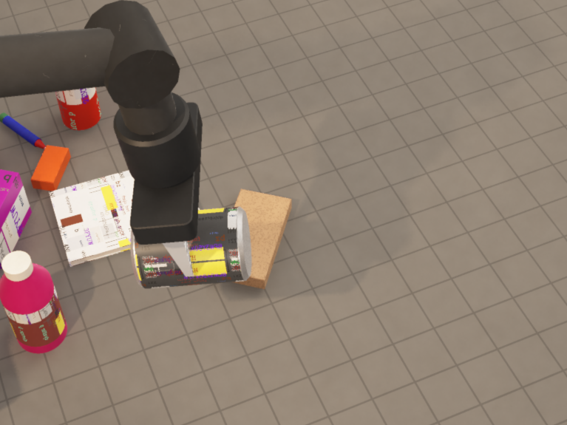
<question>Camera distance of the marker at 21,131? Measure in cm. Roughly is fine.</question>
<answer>131 cm.</answer>
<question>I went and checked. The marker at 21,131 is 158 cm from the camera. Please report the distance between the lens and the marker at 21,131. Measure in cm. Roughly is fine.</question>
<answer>158 cm.</answer>
